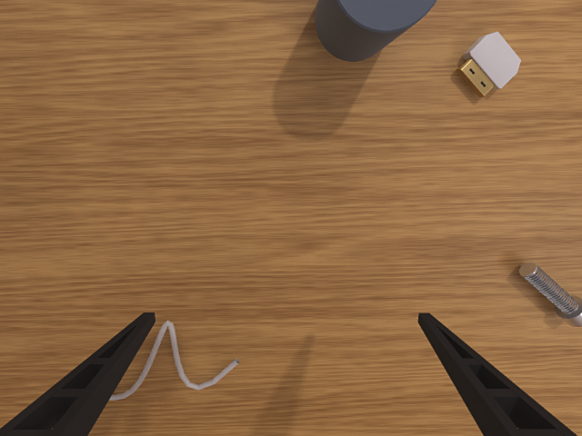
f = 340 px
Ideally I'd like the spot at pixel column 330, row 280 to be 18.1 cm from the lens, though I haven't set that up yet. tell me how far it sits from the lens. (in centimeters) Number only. 24
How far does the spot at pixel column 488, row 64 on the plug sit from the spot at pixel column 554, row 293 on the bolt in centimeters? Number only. 15.6
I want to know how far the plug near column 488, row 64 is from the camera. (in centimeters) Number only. 19.6
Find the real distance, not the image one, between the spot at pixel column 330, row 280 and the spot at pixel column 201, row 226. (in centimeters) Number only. 9.6
